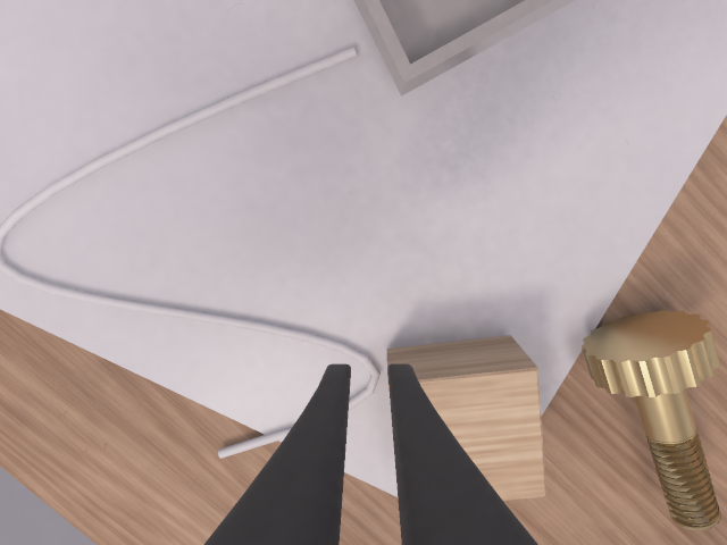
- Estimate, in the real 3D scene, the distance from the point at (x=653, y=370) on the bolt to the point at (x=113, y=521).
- 26.6 centimetres.
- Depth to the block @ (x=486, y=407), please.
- 19.8 centimetres.
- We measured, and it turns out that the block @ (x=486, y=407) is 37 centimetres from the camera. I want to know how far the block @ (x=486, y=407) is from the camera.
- 37 centimetres.
